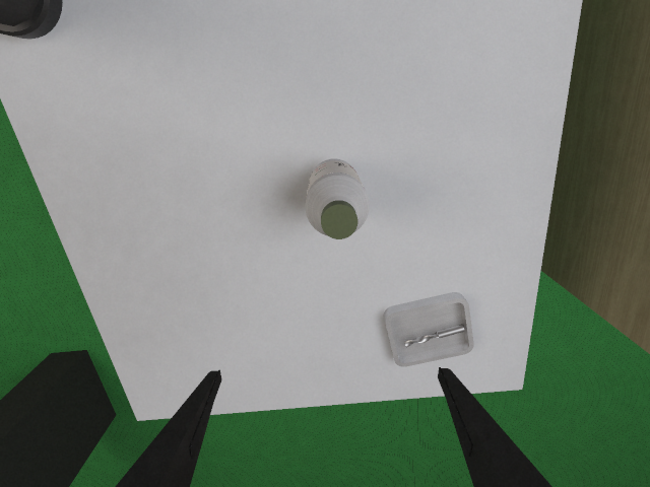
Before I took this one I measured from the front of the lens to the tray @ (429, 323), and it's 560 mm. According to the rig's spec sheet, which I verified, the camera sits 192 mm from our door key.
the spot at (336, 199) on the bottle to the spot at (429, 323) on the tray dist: 323 mm
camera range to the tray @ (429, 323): 560 mm
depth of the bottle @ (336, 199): 338 mm
